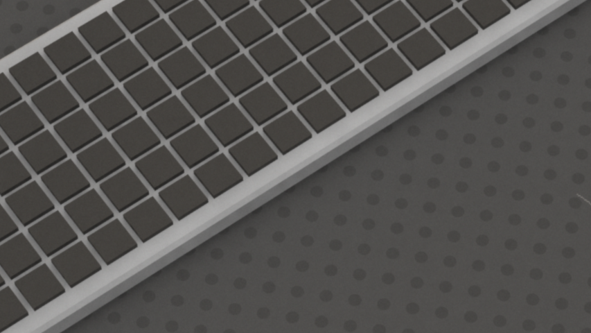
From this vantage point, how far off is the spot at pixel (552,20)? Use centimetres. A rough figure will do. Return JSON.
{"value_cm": 114}
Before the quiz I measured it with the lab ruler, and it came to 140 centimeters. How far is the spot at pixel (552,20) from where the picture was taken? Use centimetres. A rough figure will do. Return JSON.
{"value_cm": 140}
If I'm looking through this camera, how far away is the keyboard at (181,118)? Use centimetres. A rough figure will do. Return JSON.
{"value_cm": 135}
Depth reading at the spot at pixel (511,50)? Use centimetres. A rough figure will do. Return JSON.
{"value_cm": 139}
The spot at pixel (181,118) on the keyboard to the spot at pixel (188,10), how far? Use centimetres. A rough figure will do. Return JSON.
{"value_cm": 7}
